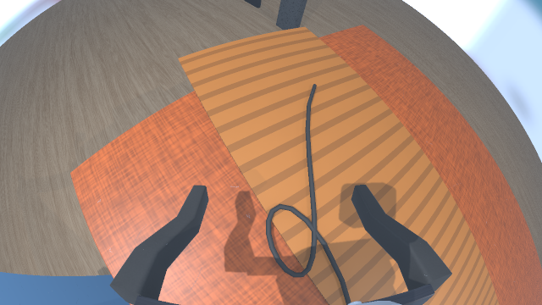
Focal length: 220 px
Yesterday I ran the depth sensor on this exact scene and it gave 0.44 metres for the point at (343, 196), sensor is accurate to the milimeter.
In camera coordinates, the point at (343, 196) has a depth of 0.44 metres.
